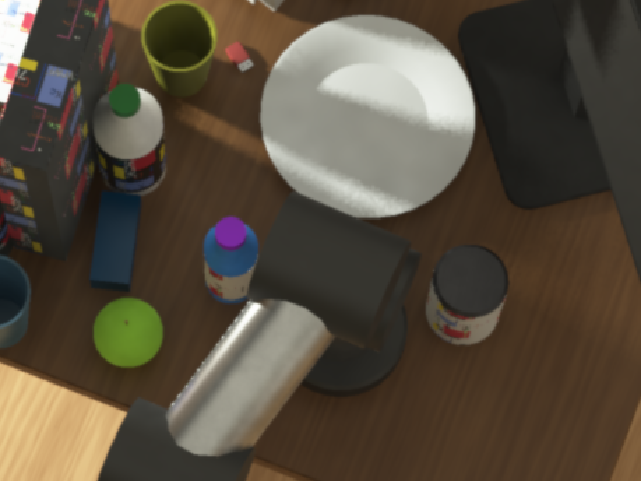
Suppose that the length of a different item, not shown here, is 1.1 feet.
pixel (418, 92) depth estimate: 9.1 feet
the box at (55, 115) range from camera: 8 feet
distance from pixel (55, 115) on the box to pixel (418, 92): 1.5 feet
